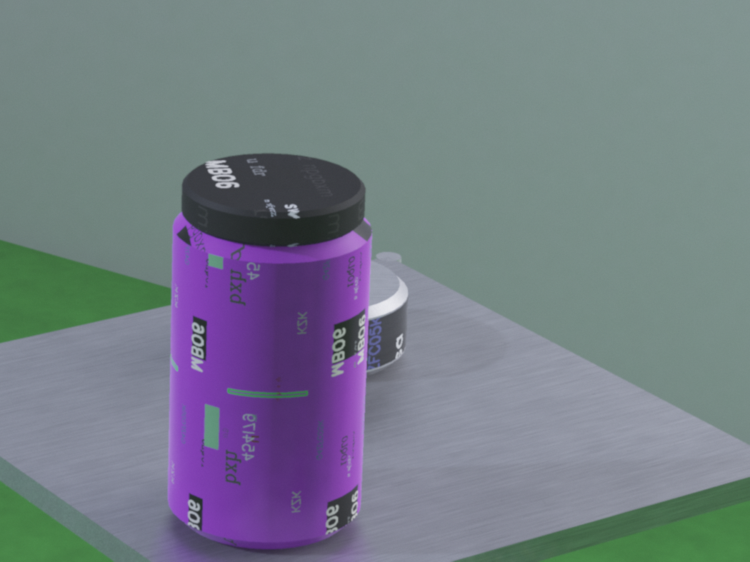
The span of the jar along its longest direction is 16 cm.
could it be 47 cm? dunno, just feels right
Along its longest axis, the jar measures 16 cm.
